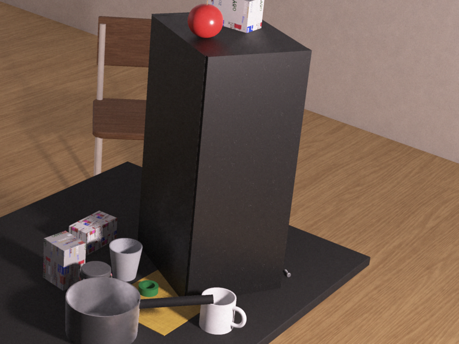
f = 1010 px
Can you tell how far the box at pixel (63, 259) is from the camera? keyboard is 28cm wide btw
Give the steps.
True size ≈ 14.8 cm
Edge pixels: (63, 290), (65, 231)
Size in the image = √((65 − 63)² + (290 − 231)²) = 59 px
Depth = focal length × true size ÷ size in the image = 1010 × 14.8 ÷ 59 = 253.4 cm
